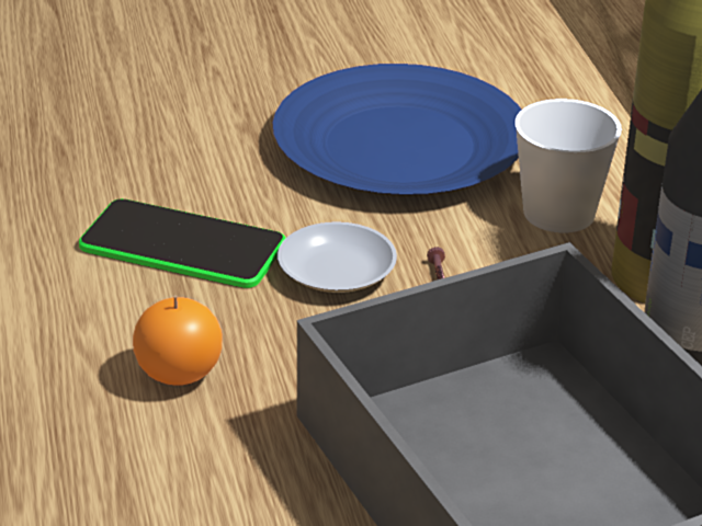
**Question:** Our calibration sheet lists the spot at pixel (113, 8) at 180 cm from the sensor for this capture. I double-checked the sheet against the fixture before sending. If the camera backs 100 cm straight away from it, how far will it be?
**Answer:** 280 cm

